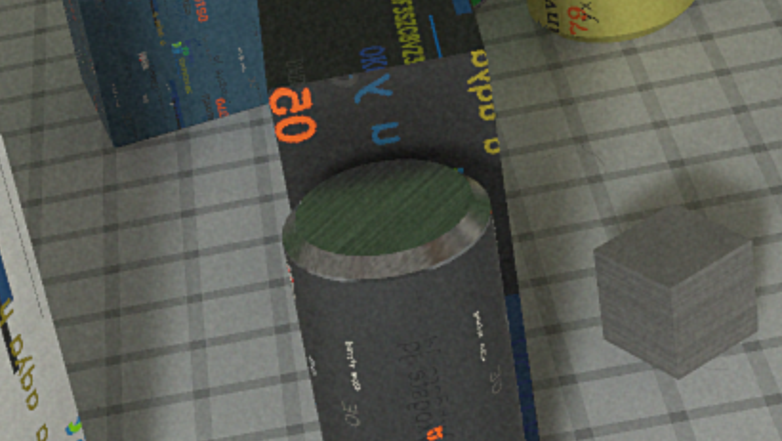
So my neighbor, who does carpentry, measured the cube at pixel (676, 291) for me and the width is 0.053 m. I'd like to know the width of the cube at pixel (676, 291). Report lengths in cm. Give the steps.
True span = 5.3 cm (as stated)
So the width is 5.3 cm.
